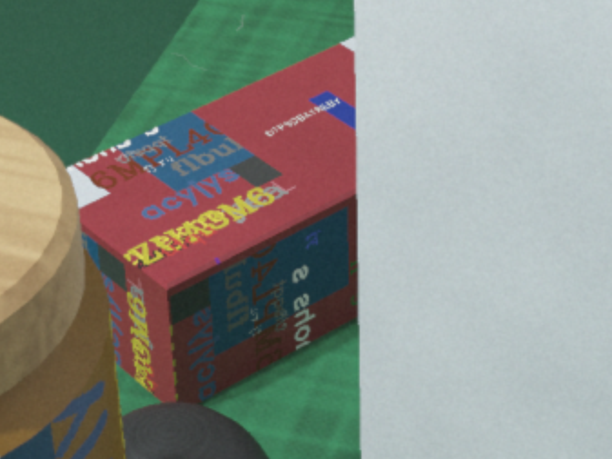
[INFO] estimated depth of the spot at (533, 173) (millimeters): 259
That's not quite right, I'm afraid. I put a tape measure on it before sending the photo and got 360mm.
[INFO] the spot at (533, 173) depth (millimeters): 360
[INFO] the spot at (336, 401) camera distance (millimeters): 605
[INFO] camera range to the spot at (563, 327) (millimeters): 376
